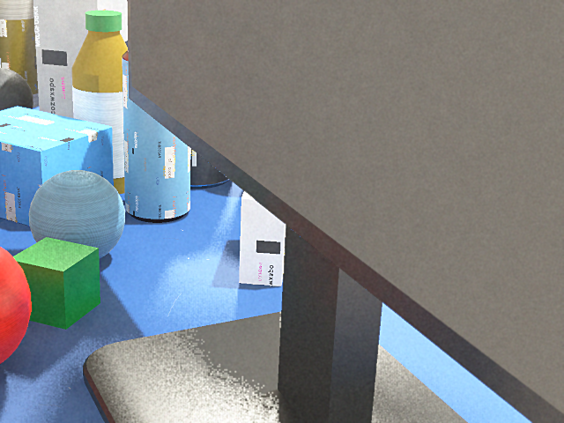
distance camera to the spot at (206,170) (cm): 79.6
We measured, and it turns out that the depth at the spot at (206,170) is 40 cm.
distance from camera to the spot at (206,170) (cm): 40
